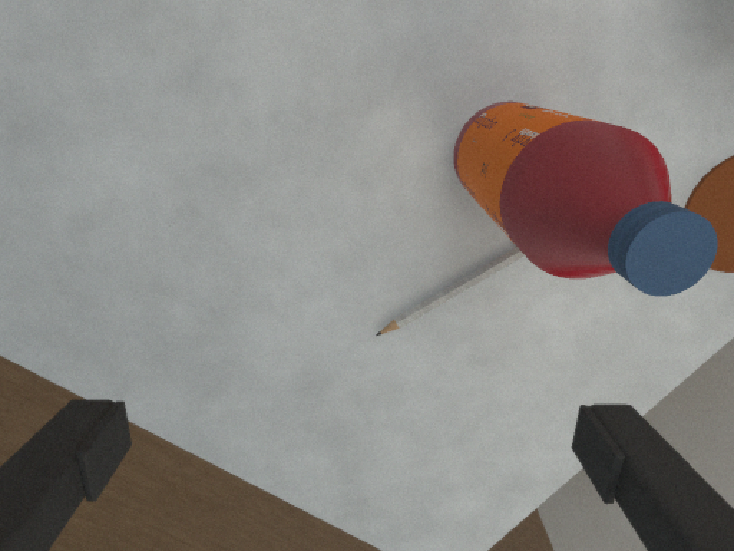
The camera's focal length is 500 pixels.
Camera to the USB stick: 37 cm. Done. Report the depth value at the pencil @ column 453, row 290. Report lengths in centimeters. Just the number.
38.1

